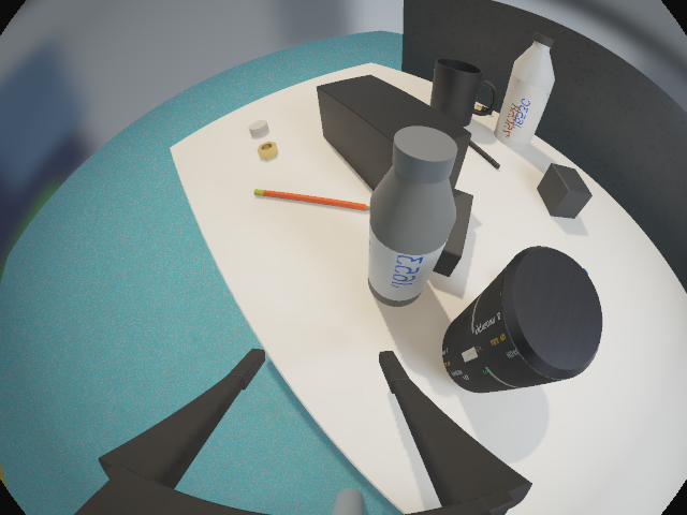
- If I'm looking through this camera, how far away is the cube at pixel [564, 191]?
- 21.9 cm
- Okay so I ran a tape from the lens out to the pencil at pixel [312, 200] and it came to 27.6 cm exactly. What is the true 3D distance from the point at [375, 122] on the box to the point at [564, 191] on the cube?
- 24.1 cm
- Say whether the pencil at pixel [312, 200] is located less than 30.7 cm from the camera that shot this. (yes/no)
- yes
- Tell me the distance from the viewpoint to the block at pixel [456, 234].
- 20.2 cm
